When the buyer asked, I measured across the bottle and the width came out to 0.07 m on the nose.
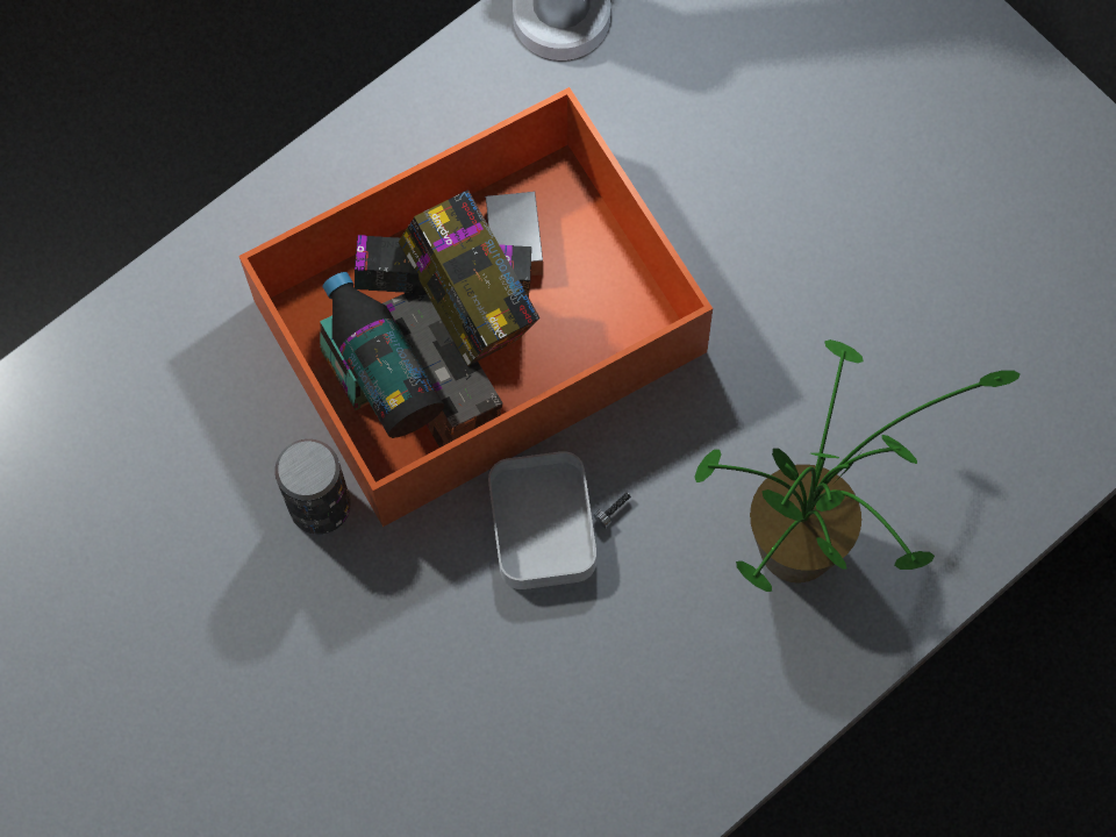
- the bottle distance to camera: 2.47 m
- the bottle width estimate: 0.07 m
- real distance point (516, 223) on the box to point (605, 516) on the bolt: 0.37 m
